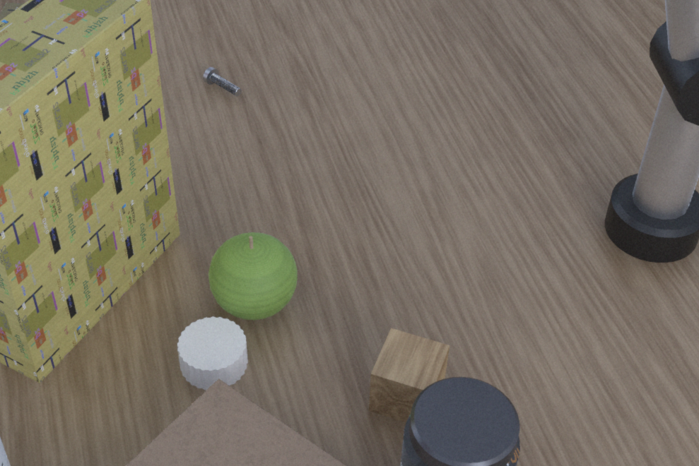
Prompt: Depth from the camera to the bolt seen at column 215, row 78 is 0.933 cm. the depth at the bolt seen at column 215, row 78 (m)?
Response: That 0.933 cm doesn't fit this picture. I'd estimate 0.933 m.

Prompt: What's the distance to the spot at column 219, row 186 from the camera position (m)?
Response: It's 0.85 m away.

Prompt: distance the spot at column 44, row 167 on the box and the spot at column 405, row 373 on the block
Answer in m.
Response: Around 0.256 m, point to point.

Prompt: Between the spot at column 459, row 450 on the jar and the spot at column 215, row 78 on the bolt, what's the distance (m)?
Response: My estimate is 0.48 m.

